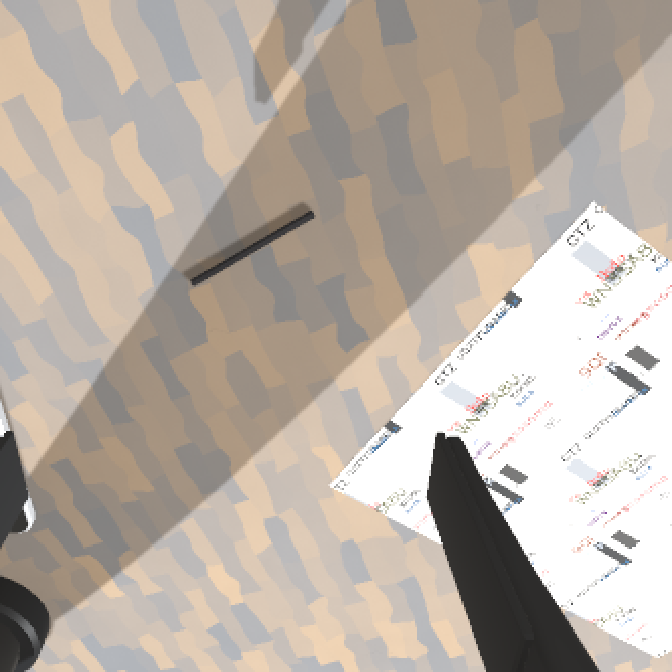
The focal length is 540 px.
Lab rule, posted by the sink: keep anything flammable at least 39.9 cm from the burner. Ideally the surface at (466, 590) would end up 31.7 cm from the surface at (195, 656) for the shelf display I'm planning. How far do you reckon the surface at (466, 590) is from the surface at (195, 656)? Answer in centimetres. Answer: 38.2 cm
